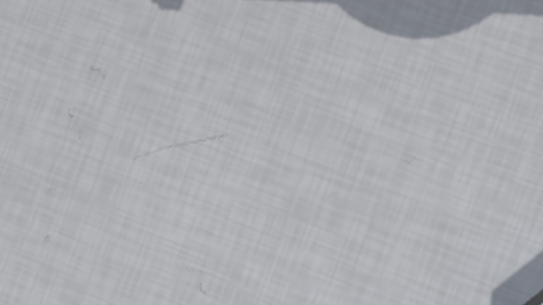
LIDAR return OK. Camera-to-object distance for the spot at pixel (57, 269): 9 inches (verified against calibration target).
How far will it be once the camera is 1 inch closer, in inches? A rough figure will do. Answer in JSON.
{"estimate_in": 8}

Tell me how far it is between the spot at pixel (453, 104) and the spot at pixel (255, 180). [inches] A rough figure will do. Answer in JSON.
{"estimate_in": 2}

